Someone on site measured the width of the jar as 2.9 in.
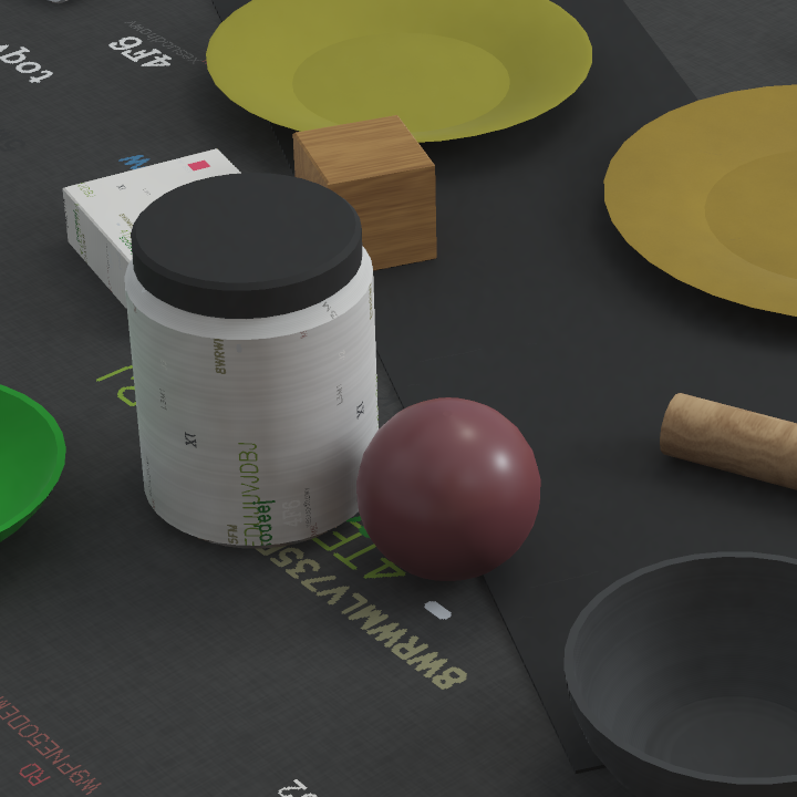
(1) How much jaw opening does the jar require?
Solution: 2.9 in
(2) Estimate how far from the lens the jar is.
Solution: about 31.1 in
